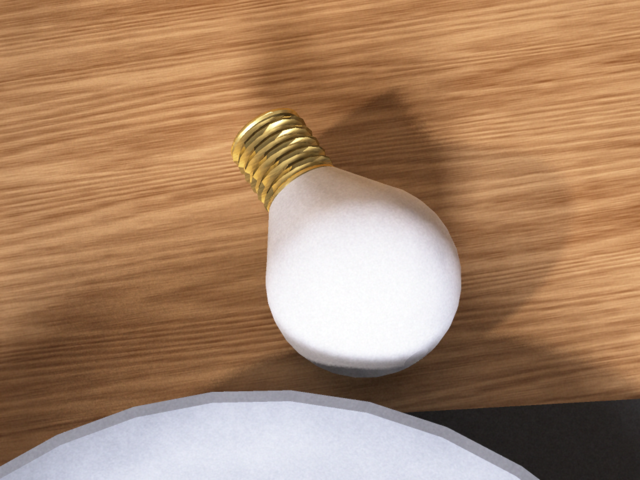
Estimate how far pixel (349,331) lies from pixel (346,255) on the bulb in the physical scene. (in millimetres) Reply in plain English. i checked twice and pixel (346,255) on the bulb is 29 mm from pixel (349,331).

That's given as 29 mm.

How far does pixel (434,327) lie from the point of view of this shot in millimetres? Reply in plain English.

It's 411 mm away.

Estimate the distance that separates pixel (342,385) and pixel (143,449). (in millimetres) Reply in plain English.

Straight line: 99 mm.

